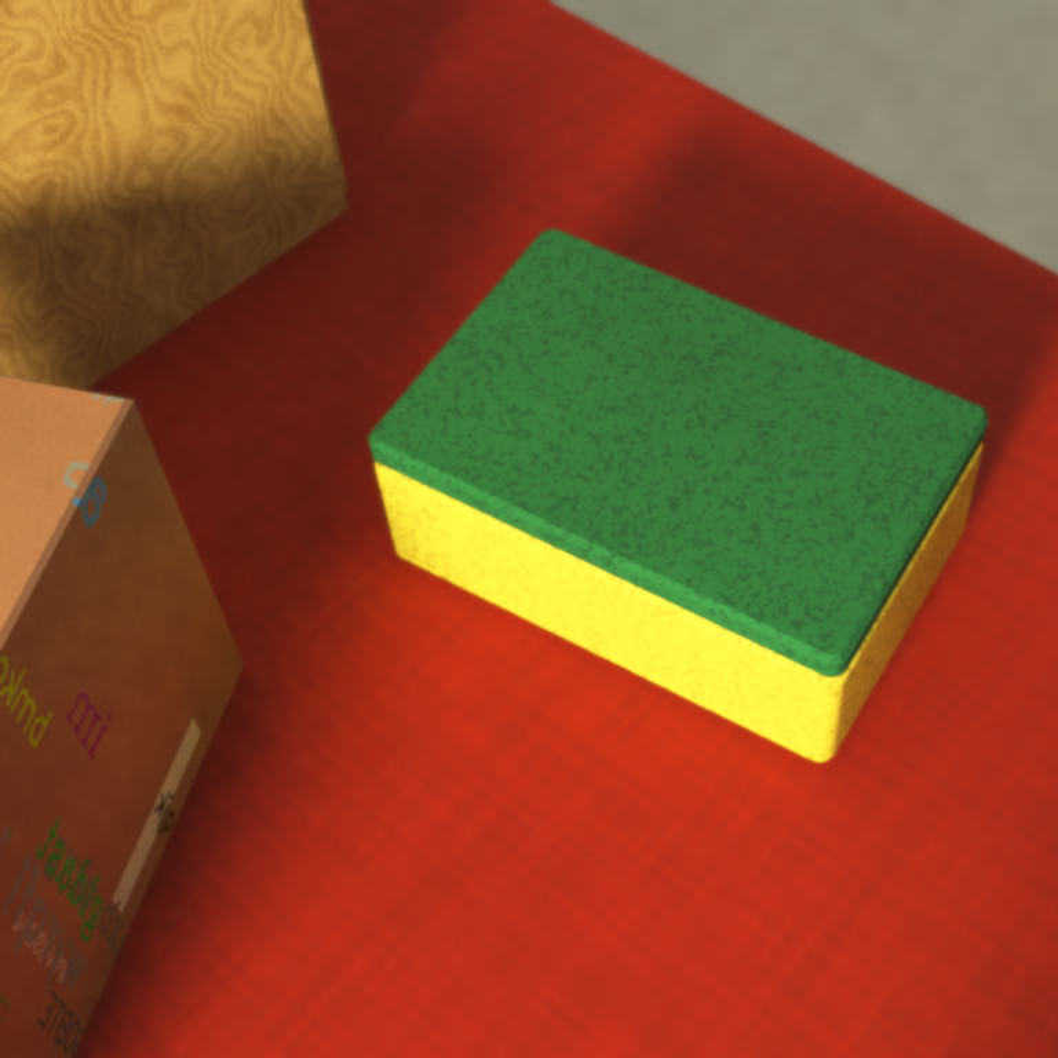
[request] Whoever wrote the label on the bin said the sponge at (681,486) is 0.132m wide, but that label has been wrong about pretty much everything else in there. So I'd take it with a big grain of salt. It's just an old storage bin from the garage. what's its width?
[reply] about 0.064m
